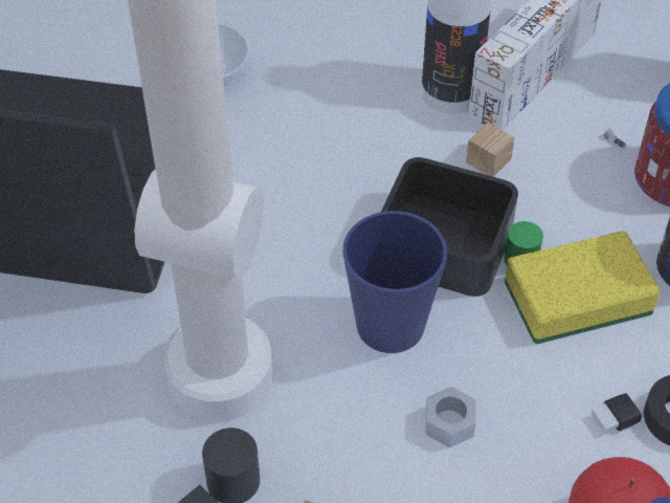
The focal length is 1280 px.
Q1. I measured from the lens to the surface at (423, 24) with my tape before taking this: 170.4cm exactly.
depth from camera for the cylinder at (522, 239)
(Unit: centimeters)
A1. 141.3cm

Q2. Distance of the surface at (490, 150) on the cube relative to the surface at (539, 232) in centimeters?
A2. 13.7cm

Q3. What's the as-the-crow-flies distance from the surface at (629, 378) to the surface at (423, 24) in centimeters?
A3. 59.3cm

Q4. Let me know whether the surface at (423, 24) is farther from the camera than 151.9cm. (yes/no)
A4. yes

